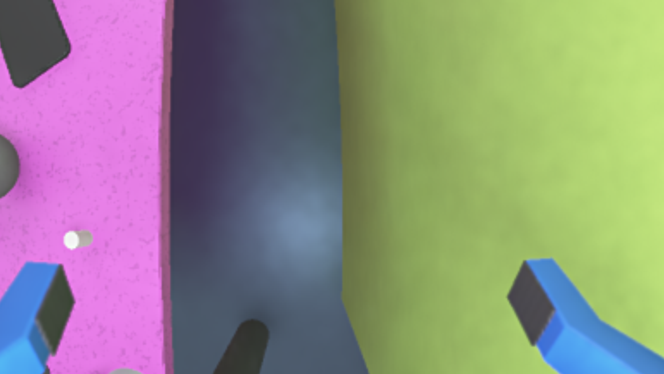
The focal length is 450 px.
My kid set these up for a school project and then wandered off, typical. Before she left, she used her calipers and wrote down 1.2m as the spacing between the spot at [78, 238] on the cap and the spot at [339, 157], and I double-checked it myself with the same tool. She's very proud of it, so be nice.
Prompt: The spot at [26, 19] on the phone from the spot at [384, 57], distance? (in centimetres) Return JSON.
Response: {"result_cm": 55}

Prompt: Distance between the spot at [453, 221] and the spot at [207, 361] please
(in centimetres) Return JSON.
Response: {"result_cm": 141.4}

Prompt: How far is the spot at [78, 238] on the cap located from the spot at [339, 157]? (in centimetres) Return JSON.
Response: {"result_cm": 120}

